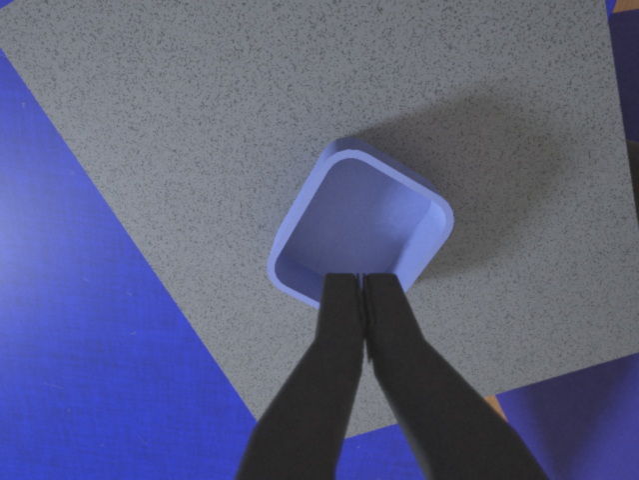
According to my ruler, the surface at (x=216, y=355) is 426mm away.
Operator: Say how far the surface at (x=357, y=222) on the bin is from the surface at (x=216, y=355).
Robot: 210mm.
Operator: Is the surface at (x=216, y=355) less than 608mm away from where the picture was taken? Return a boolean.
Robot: True
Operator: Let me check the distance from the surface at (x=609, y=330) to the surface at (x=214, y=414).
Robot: 426mm.
